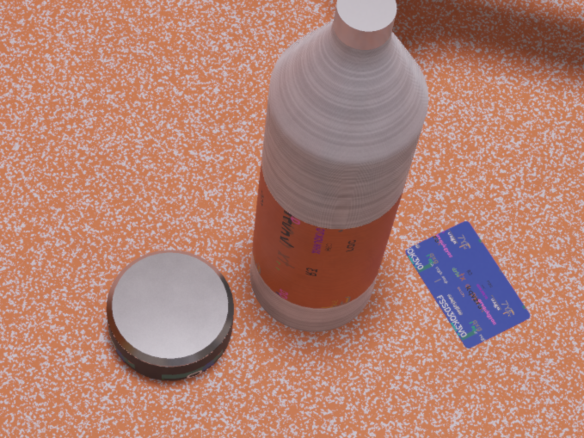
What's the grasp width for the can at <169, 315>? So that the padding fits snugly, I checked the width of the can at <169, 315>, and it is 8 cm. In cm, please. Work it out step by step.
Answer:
Actual size ≈ 8.0 cm (given)
So the width is 8.0 cm.
